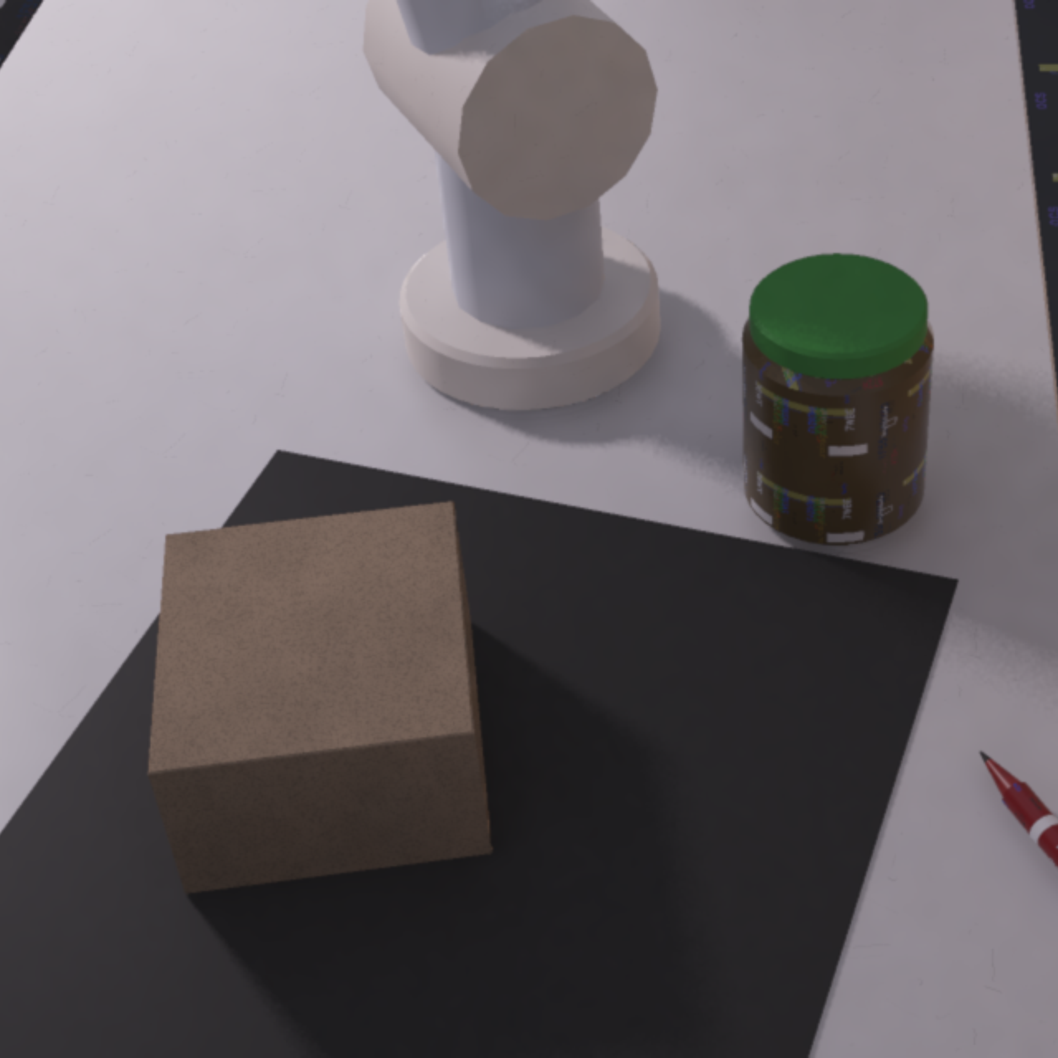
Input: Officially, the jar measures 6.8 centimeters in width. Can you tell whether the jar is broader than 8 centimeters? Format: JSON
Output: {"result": false}
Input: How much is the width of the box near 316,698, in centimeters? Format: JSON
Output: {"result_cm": 10.1}
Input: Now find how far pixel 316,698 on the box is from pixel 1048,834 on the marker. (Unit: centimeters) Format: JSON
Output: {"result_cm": 23.7}
